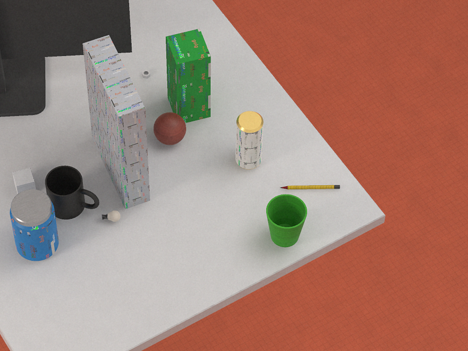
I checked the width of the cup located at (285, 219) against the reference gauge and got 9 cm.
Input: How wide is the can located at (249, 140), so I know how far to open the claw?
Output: 6 cm wide.
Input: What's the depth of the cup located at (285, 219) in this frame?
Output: That's 388 cm.
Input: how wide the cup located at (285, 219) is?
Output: No need to estimate: it's 9 cm.
